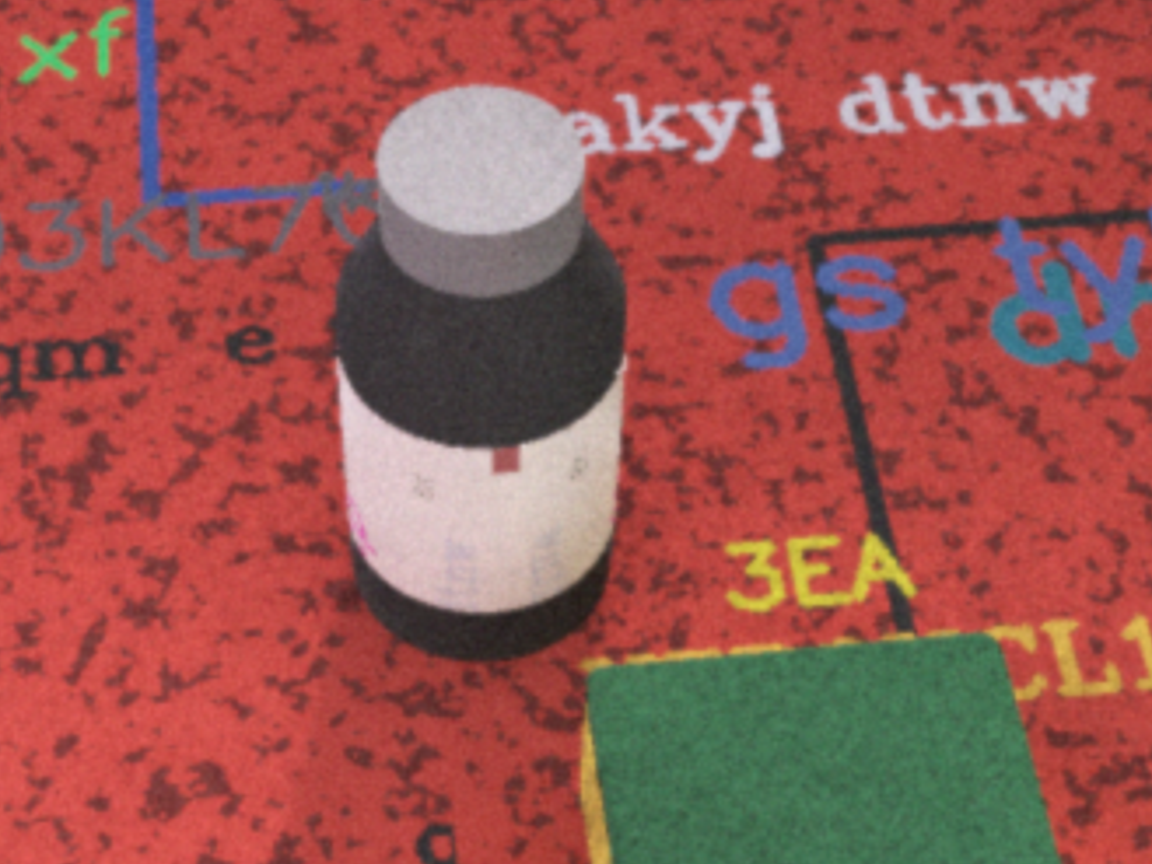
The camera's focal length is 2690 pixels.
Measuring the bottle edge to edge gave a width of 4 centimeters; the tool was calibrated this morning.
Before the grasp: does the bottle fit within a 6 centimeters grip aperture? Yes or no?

Yes

